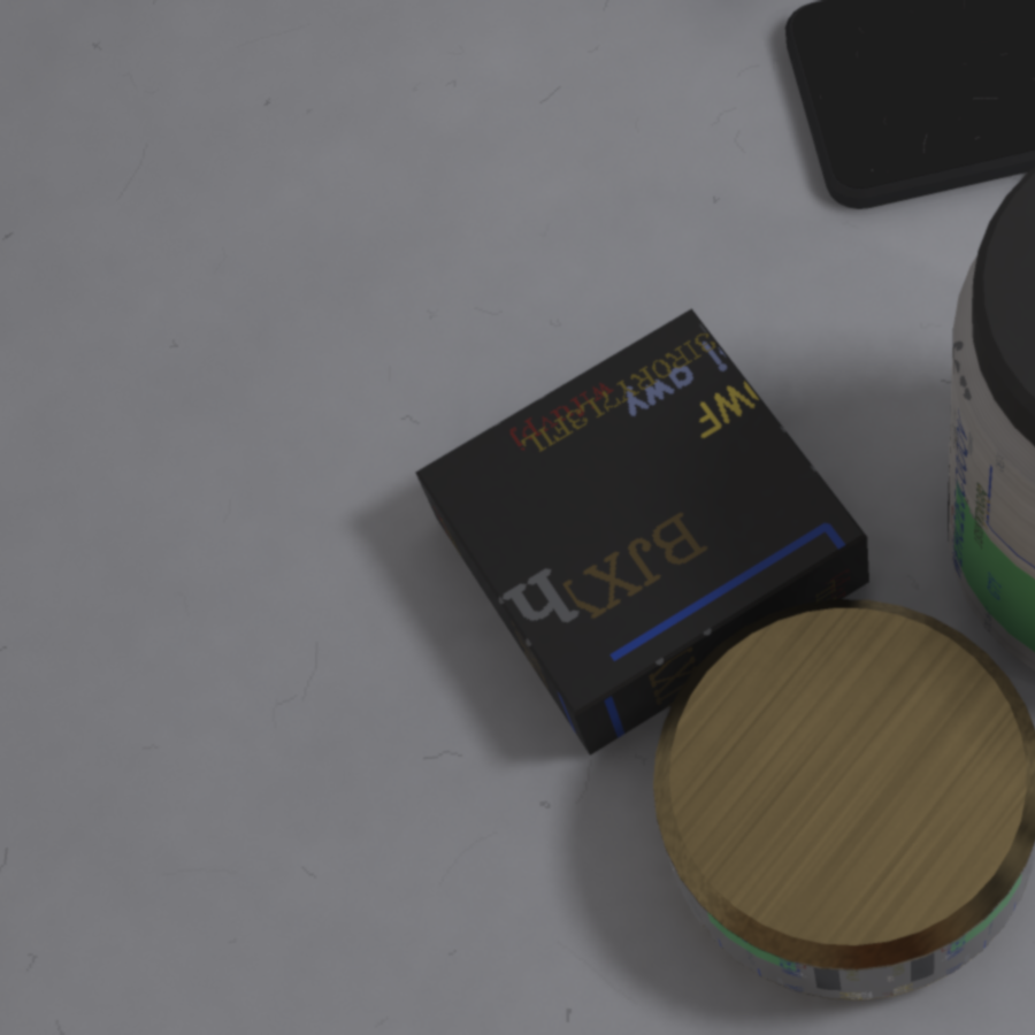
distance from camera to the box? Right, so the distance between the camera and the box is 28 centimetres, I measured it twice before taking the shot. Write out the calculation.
Distance from the camera = 28.0 cm (your figure)
There's nothing to calculate: the depth is 28.0 cm.
